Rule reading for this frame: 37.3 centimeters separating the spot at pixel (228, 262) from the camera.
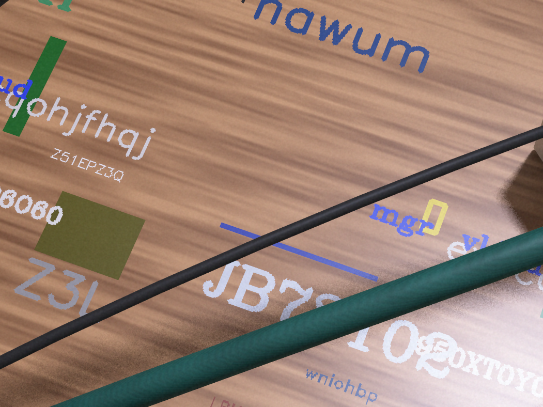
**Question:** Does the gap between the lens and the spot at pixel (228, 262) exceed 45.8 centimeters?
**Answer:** no

